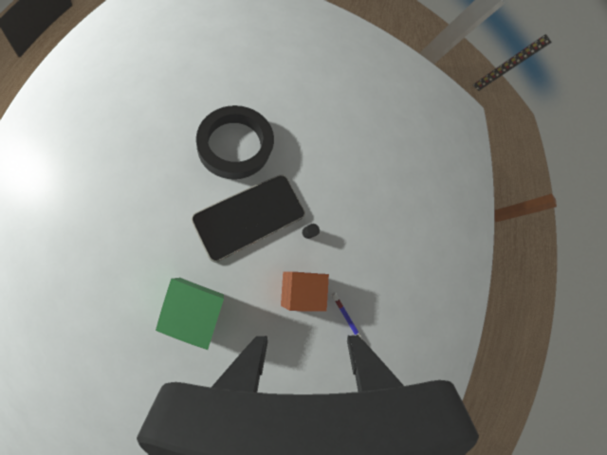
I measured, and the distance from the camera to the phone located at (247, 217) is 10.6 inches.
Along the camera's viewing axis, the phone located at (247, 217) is 10.6 inches out.
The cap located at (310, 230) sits 10.9 inches from the camera.
